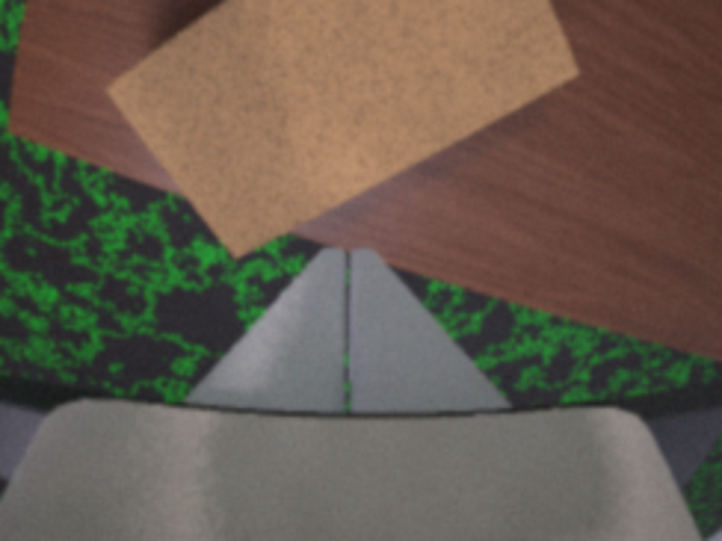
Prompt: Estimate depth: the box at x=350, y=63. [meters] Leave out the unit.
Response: 0.262

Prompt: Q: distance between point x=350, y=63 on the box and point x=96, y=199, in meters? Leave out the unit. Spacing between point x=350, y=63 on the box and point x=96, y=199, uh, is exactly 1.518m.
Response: 1.518

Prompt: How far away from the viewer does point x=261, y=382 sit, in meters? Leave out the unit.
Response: 0.084

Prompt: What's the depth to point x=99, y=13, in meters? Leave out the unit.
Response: 0.328

